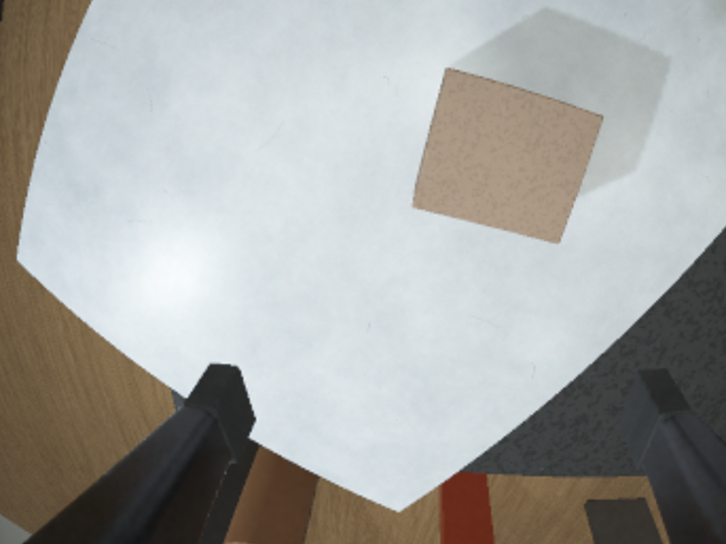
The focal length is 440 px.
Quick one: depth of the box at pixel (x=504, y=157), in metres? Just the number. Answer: 0.177
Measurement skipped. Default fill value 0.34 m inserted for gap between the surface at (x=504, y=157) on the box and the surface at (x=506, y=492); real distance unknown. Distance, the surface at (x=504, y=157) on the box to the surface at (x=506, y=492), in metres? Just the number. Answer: 1.901
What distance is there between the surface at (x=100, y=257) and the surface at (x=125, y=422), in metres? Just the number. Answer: 1.967
